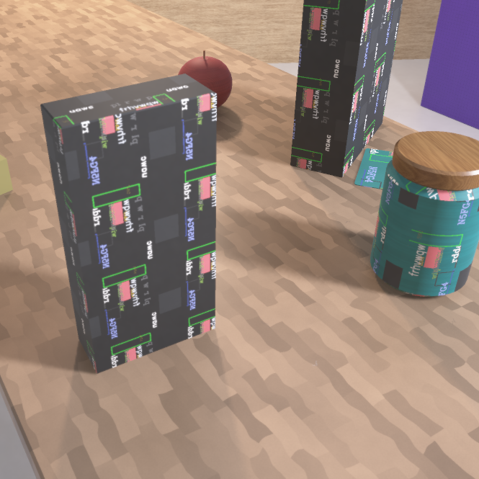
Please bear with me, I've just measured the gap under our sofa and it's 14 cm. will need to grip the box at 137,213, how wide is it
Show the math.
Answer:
Distance from the camera ≈ 38.5 cm
Opposite edges: (62, 236), (215, 211)
Apparent span = sqrt((215 - 62)^2 + (236 - 211)^2) = 155 px
Focal length ≈ 610 px
Real span = distance from the camera * apparent span / focal length = 38.5 * 155 / 610 = 9.8 cm
